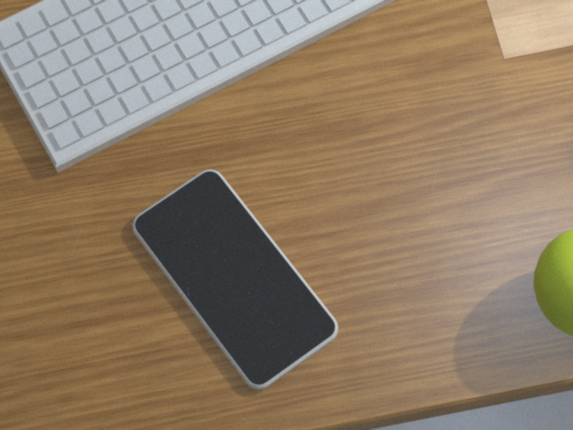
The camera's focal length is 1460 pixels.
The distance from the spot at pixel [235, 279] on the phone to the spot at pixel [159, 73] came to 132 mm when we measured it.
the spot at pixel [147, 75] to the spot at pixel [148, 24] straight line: 33 mm
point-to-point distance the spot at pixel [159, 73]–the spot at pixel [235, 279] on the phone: 132 mm
